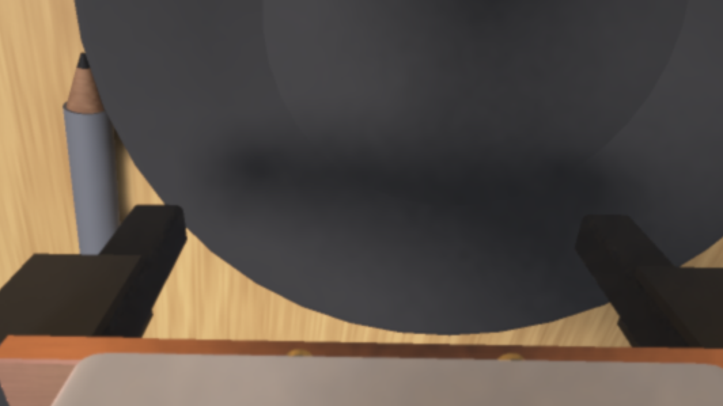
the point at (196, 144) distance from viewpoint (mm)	191
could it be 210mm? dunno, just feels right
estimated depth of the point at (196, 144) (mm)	191
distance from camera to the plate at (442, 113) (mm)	200
